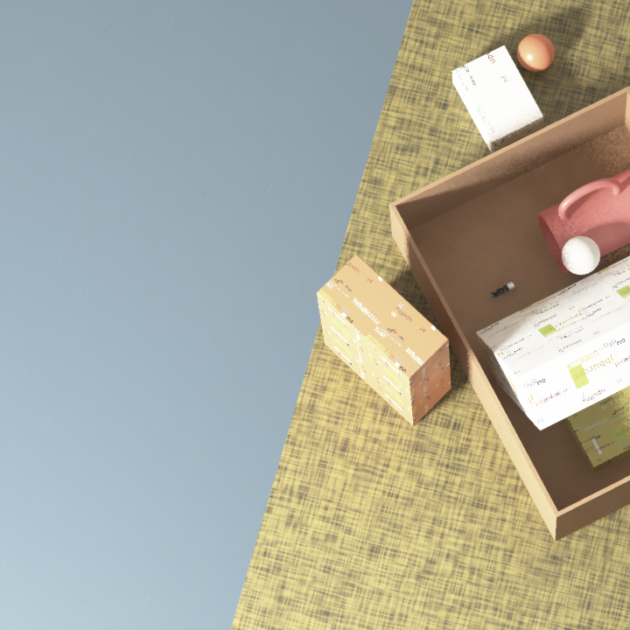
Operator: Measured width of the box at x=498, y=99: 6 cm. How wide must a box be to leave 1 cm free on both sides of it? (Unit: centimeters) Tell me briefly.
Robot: That comes to 8 cm.
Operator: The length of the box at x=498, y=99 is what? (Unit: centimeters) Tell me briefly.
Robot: Along its longest axis, the box at x=498, y=99 measures 9 cm.
